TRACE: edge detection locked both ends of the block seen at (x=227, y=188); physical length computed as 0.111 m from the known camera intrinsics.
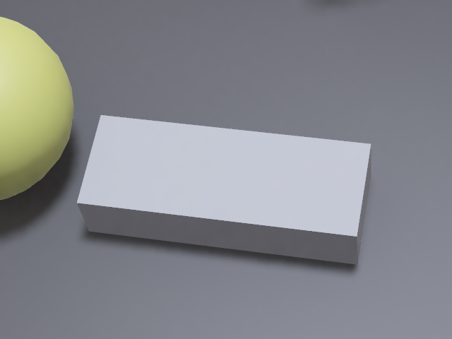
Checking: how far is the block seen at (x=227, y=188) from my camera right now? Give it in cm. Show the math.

Real size ≈ 11.1 cm (given)
Edges: (86, 169), (365, 204)
Size in the image = √((365 − 86)² + (204 − 169)²) = 281 px
Focal length ≈ 1280 px
Depth = focal length × real size ÷ size in the image = 1280 × 11.1 ÷ 281 = 50.6 cm
